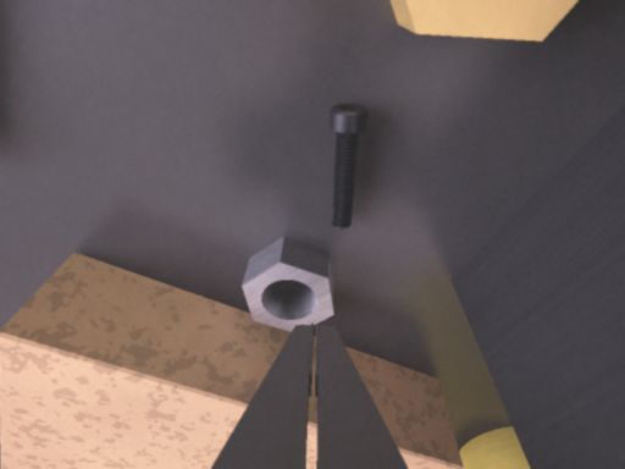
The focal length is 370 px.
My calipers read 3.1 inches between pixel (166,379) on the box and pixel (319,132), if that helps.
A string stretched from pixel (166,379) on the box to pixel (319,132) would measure 3.1 inches.
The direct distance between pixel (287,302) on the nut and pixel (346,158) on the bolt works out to 2.1 inches.
